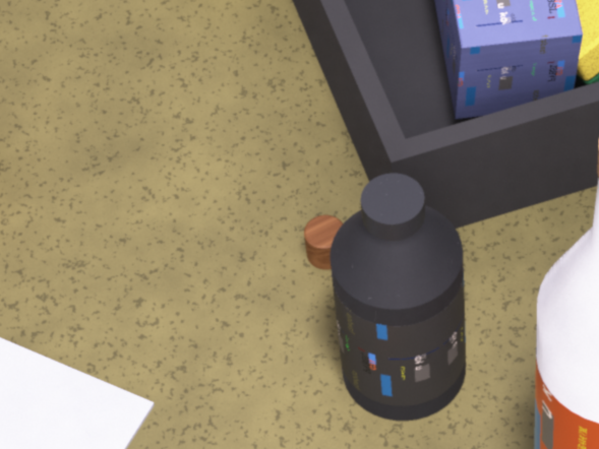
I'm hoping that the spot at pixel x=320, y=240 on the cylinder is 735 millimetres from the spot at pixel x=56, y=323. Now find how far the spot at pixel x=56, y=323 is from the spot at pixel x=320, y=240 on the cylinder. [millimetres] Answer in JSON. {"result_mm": 149}
